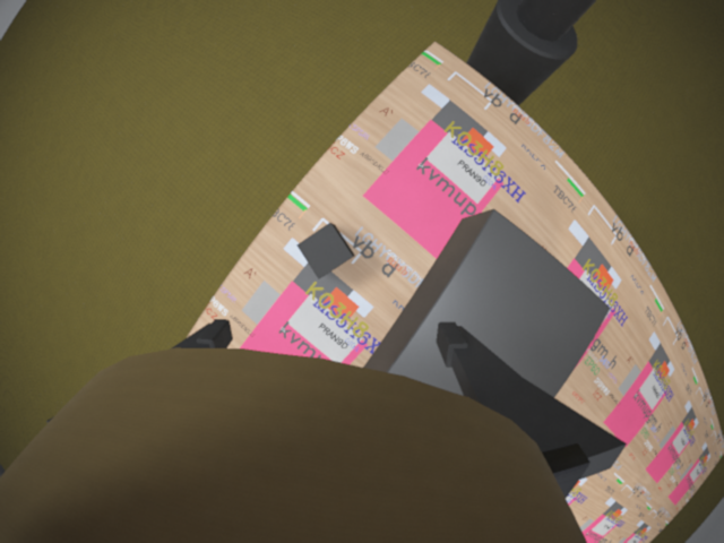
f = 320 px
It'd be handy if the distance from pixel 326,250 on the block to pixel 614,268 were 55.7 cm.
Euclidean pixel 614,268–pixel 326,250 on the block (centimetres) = 26.8
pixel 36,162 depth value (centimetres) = 105
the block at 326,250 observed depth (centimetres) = 21.7
